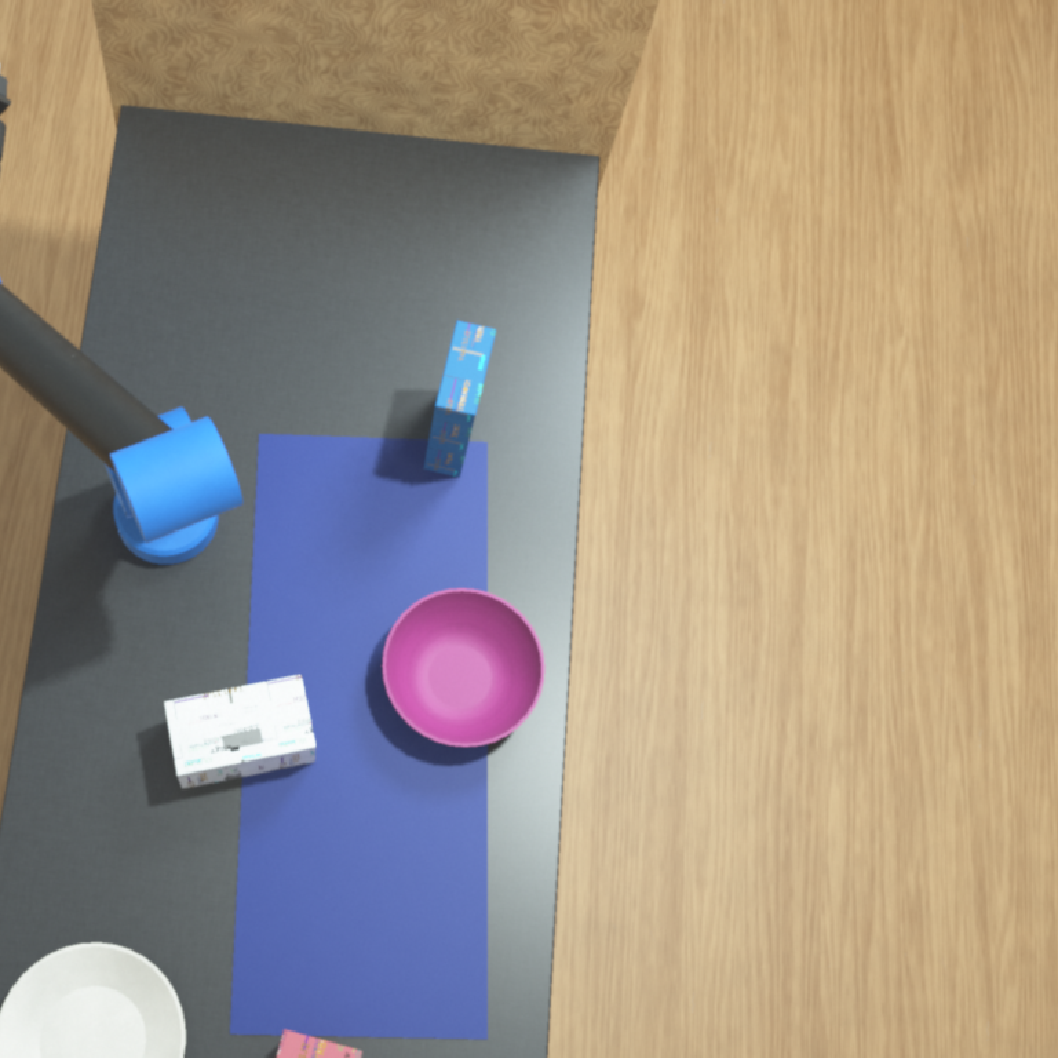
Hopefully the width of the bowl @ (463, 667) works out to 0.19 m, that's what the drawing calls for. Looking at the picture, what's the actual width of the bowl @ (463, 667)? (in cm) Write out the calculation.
Distance: about 156.3 cm
Opposite edges: (383, 667), (543, 667)
Span in the image = 543 - 383 = 160 px
Focal length: about 1660 px
Actual span = distance * span in the image / focal length = 156.3 * 160 / 1660 = 15.1 cm
